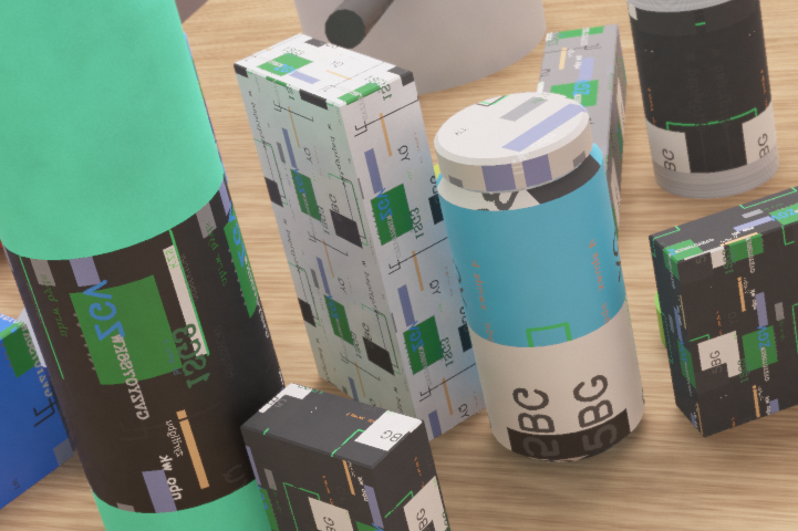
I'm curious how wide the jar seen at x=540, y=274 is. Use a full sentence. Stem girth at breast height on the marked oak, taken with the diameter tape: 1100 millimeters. For the jar seen at x=540, y=274, the width is 65 millimeters.
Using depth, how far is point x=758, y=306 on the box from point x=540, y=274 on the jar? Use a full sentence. The Euclidean distance from point x=758, y=306 on the box to point x=540, y=274 on the jar measures 92 millimeters.
